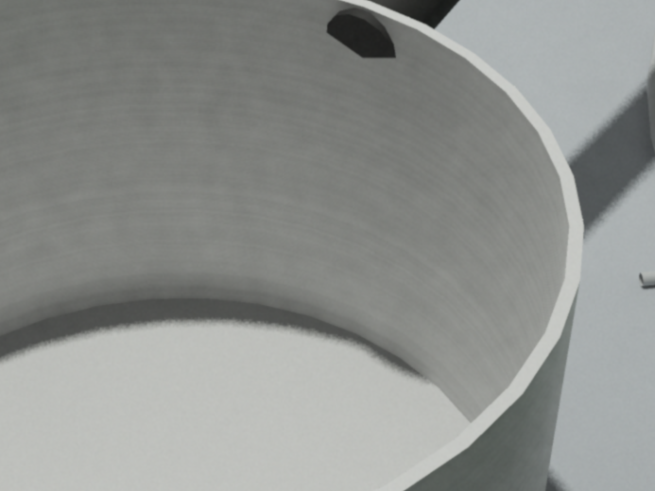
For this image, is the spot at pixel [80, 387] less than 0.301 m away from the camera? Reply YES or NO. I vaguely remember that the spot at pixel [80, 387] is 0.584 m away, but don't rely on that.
NO.
